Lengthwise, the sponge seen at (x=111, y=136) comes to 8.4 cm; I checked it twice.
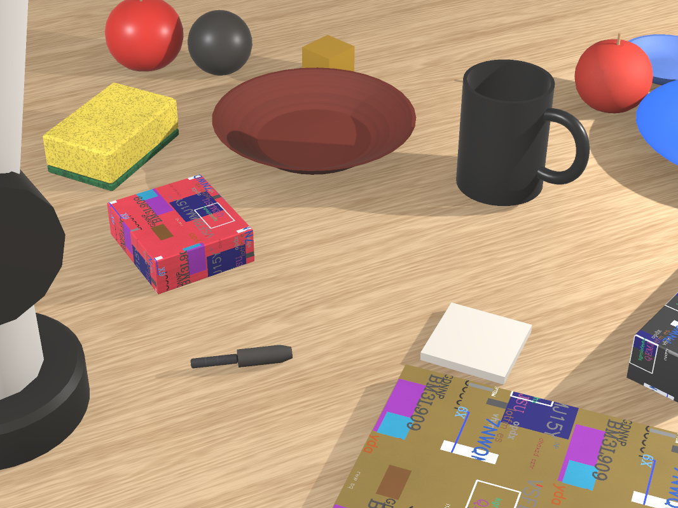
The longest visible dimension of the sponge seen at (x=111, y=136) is 8.4 cm.
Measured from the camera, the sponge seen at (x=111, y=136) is 76.4 cm away.
